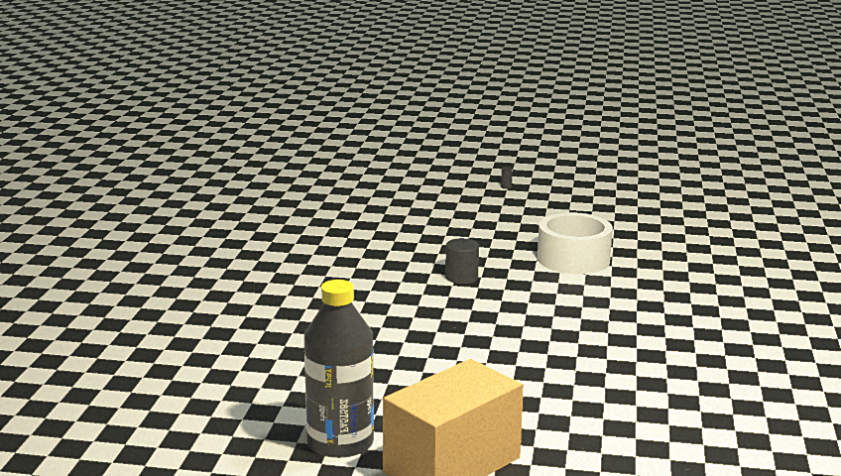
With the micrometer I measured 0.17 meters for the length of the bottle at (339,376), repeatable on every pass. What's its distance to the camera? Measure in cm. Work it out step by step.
Physical span ~ 17.0 cm (as stated)
Endpoints: (336, 280), (341, 457)
Span in pixels = sqrt((341 - 336)**2 + (457 - 280)**2) = 177 px
Focal length ~ 1240 px
Distance from the camera = focal length * physical span / span in pixels = 1240 * 17.0 / 177 = 119.1 cm
